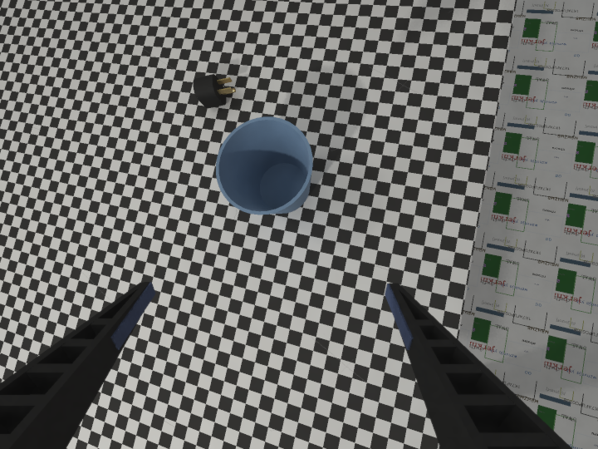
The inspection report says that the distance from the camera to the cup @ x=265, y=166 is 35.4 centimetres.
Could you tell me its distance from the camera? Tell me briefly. 35.4 centimetres.
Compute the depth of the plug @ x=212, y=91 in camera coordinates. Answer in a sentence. The camera is 35.3 centimetres from the plug @ x=212, y=91.
